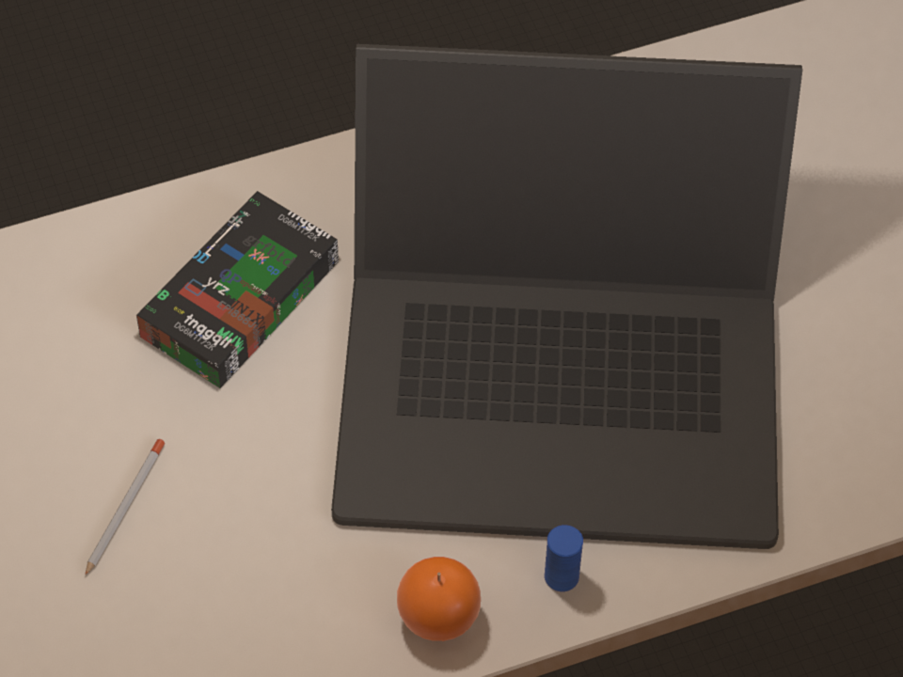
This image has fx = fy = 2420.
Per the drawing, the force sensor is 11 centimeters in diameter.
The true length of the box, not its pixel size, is 17 centimeters.
